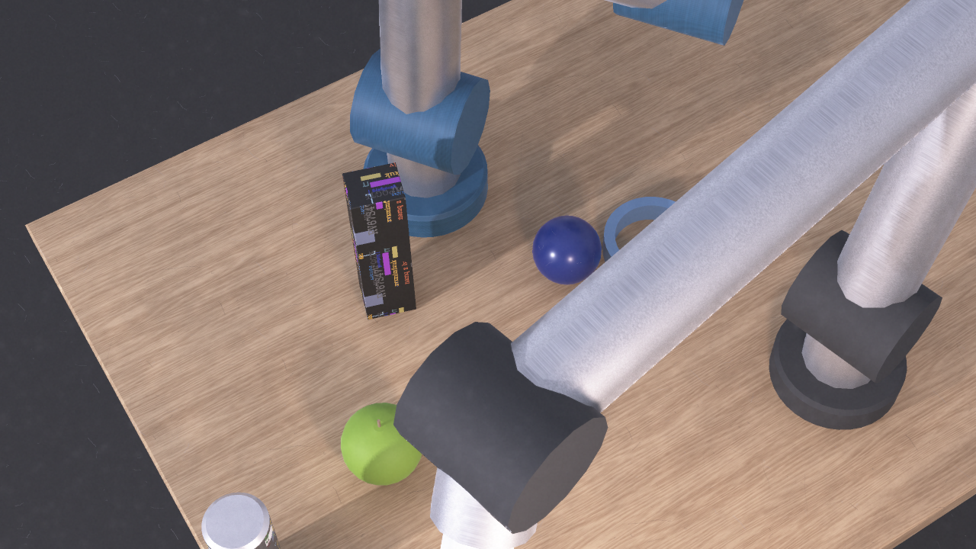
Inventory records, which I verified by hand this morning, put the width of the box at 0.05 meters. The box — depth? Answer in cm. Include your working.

Real size: about 5.0 cm (your figure)
Endpoints: (353, 245), (409, 236)
Size in the image = sqrt((409 - 353)^2 + (245 - 236)^2) = 57 px
Focal length: about 1400 px
Distance = focal length * real size / size in the image = 1400 * 5.0 / 57 = 122.8 cm
